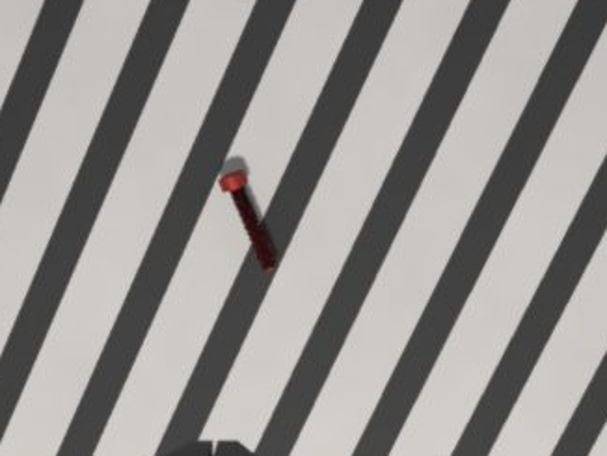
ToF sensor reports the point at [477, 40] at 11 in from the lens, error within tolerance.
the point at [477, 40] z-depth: 11 in.
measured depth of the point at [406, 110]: 11 in.
